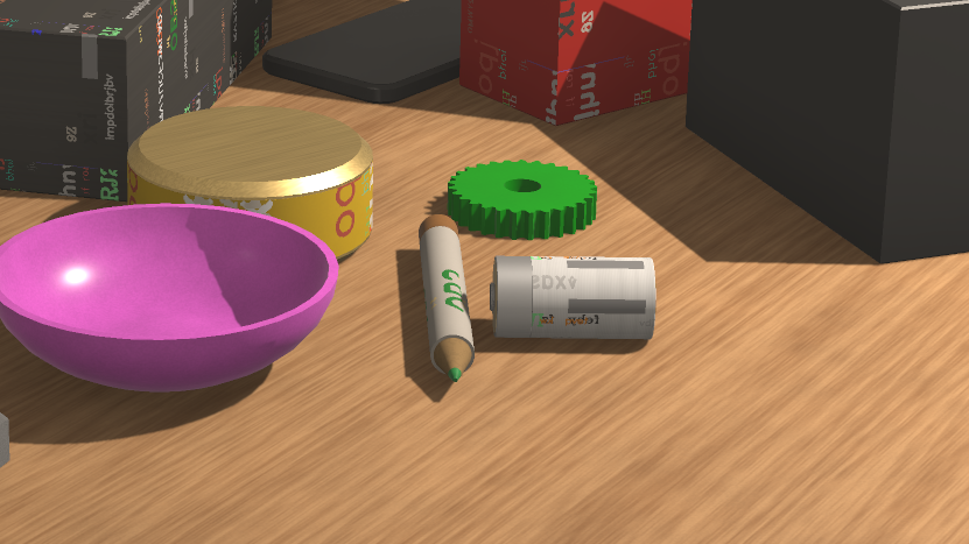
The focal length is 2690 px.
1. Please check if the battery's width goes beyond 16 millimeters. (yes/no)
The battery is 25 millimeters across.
Yes.
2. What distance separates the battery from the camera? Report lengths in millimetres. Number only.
833
